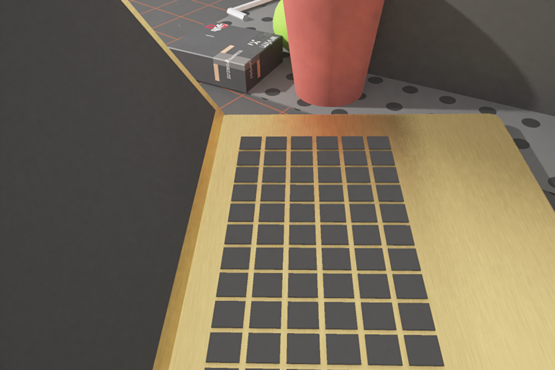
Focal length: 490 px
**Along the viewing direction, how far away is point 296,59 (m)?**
0.41 m

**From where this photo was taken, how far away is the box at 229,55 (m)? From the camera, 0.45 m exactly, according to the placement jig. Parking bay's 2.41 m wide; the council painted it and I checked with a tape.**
0.45 m

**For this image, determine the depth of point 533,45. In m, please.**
0.39 m

